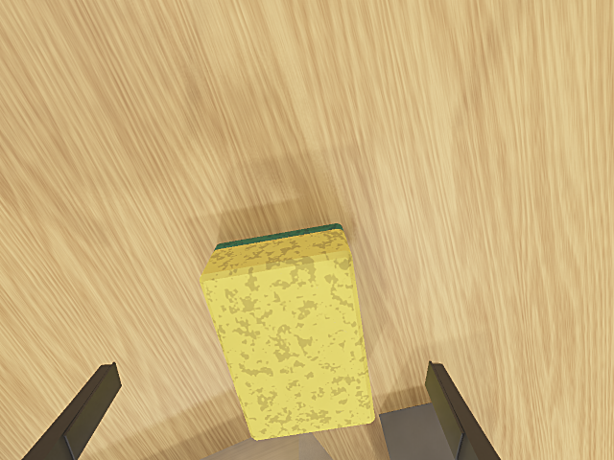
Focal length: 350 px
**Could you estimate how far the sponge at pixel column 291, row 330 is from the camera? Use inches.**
That's 5.8 inches.

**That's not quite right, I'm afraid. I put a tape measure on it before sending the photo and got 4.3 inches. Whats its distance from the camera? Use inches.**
That's given as 4.3 inches.

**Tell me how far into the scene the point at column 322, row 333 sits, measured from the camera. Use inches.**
4.3 inches.

